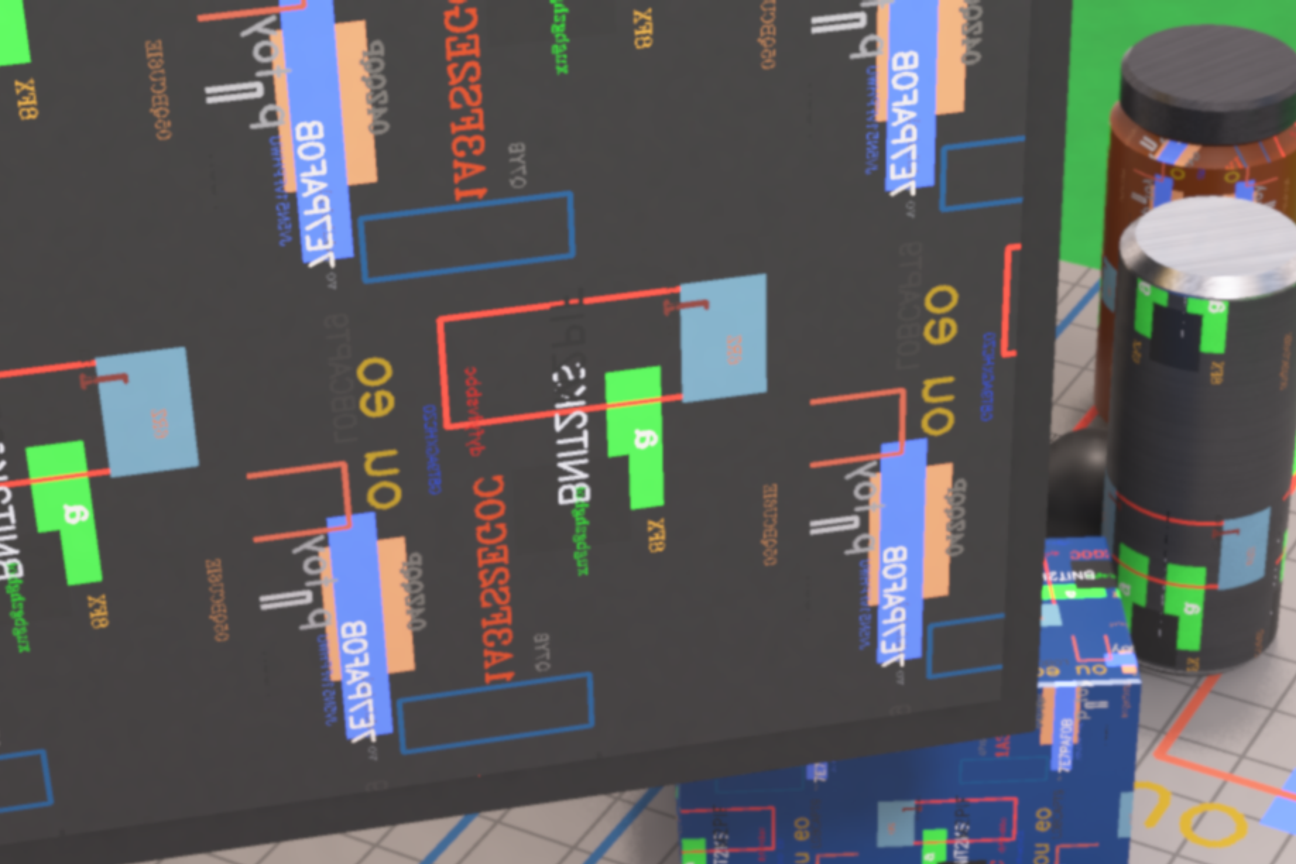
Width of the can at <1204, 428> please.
2.1 inches
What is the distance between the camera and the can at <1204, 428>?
38.2 inches
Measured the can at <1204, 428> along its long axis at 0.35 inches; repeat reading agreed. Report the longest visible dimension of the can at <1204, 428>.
I think there's been a mix-up: it looks like 5.5 inches, not 0.35 inches.
